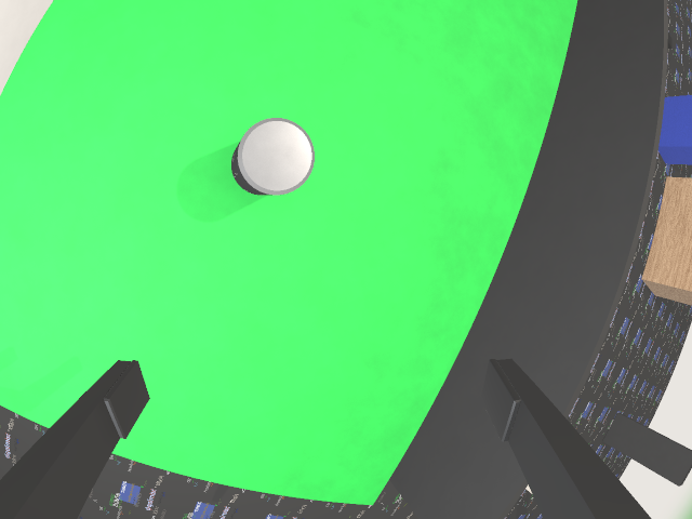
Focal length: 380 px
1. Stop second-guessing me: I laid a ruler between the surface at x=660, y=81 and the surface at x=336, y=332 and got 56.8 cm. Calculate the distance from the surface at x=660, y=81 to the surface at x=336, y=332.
56.8 cm
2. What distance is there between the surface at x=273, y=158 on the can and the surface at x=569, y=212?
42.9 cm
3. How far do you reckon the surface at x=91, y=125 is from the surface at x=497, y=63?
46.7 cm
